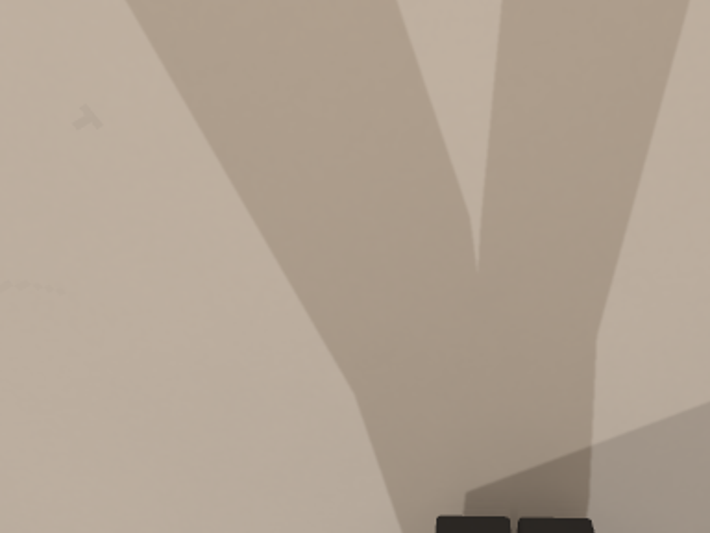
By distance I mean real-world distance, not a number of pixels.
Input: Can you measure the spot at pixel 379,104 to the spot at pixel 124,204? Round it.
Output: 2 centimetres
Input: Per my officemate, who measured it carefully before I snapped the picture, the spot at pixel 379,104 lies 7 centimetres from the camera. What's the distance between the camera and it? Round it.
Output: 7 centimetres
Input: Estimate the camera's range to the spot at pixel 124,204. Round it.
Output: 8 centimetres
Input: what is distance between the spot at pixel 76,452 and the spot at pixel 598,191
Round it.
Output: 5 centimetres
